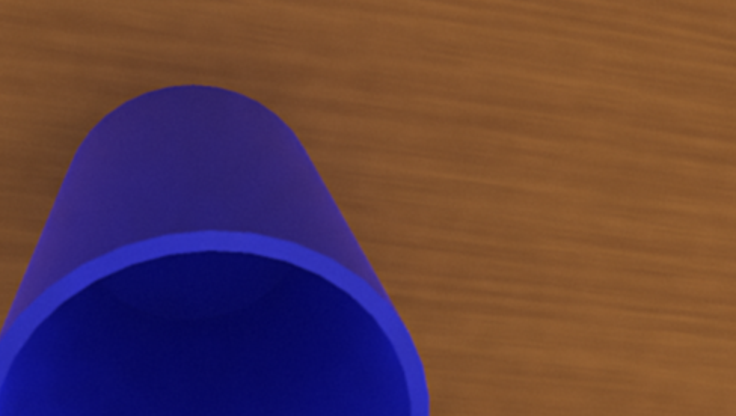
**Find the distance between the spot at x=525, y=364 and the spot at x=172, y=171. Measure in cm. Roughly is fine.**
I get 16 cm.

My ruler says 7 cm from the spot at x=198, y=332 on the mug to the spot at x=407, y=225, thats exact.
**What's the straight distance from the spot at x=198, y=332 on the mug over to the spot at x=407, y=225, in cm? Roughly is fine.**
Straight line: 7 cm.

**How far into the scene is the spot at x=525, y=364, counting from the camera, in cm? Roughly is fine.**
Depth: 26 cm.

